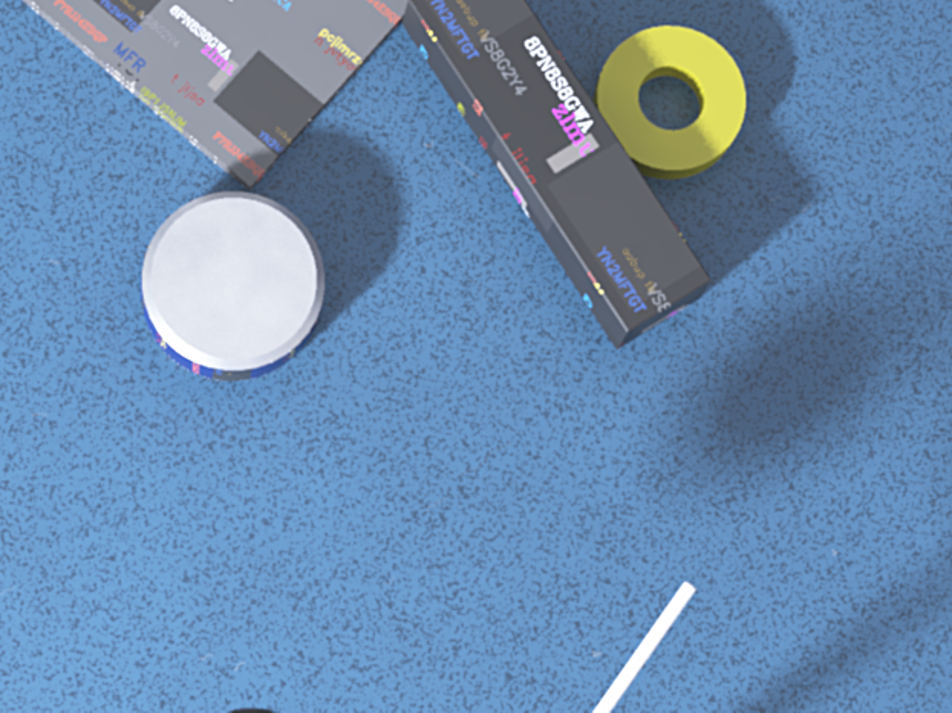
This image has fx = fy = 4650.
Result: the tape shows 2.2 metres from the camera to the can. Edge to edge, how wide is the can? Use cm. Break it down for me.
Depth = 220.0 cm (from the question)
Opposite edges: (141, 286), (323, 286)
Size in pixels = 323 − 141 = 182 px
Physical size = depth × size in pixels / focal length = 220.0 × 182 / 4650 = 8.6 cm
